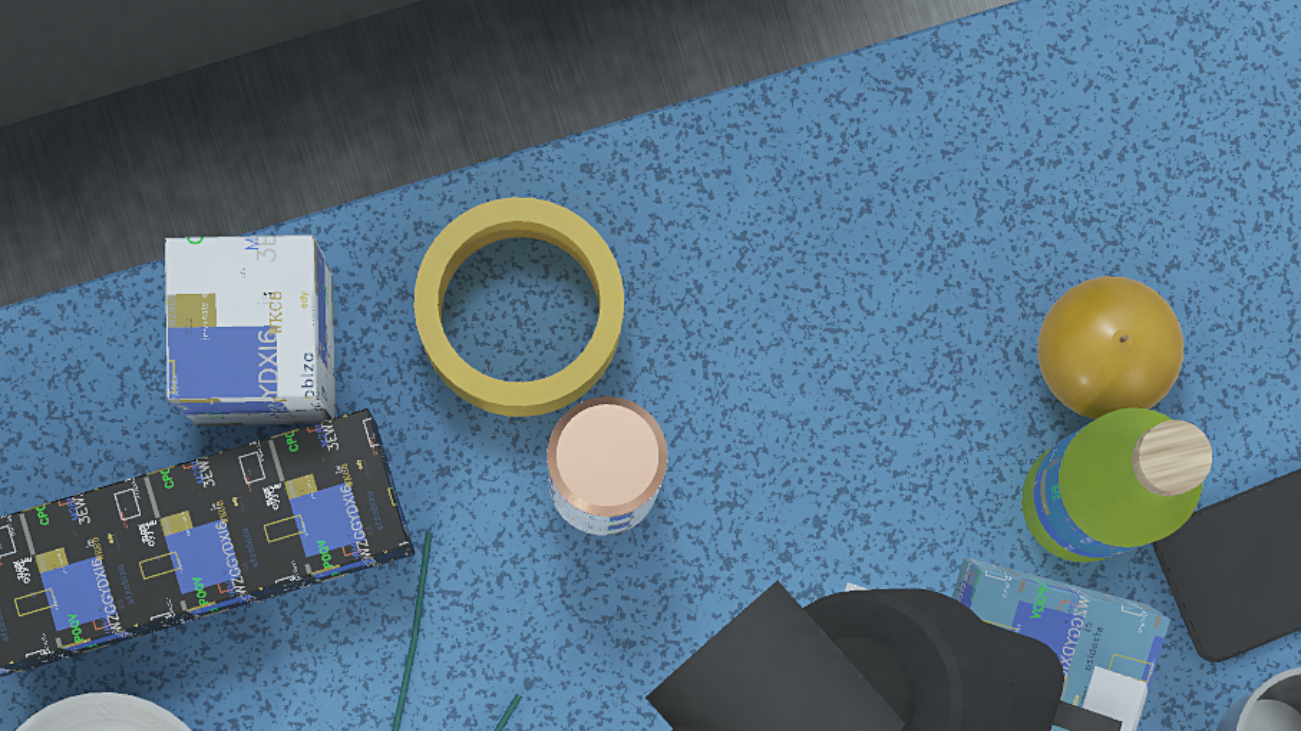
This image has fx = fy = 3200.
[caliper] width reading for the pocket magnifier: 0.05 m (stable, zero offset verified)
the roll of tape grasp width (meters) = 0.1
